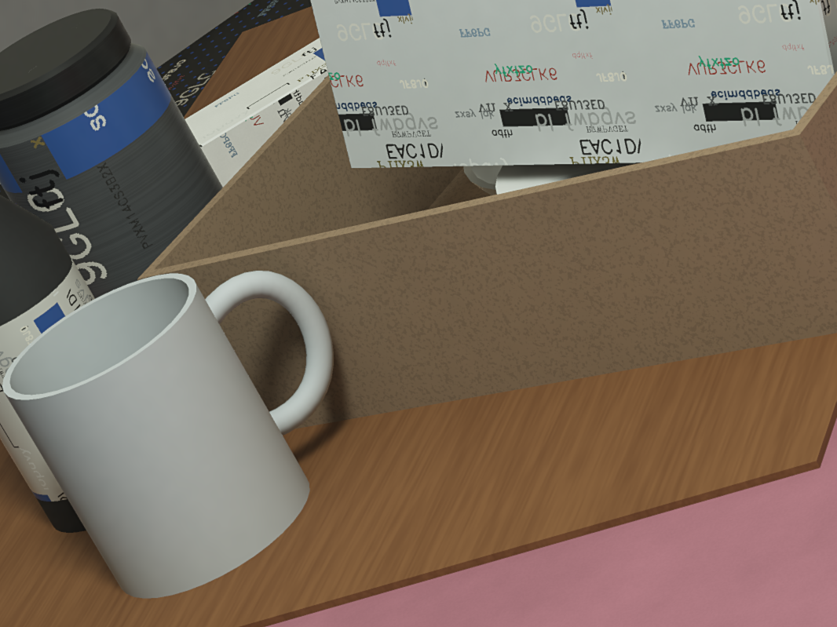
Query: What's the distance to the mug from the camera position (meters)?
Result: around 1.34 meters
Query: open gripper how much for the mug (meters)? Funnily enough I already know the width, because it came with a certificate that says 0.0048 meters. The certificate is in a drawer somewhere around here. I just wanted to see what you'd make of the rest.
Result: Roughly 0.11 meters. The 0.0048 meters figure must have the wrong number or unit.
